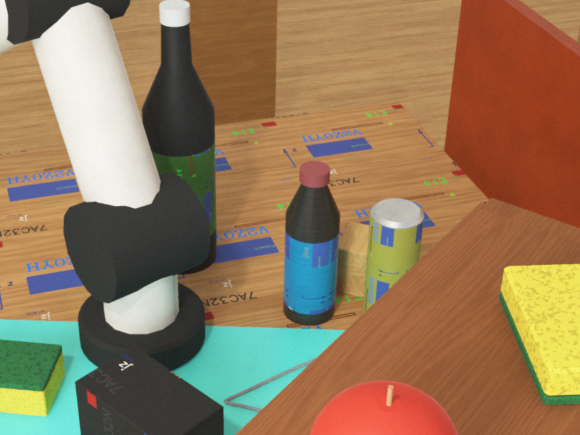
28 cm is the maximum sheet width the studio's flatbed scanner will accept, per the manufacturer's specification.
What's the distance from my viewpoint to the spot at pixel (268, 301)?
114.8 cm
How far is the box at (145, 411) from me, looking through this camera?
88.1 cm
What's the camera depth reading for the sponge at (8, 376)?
98 cm
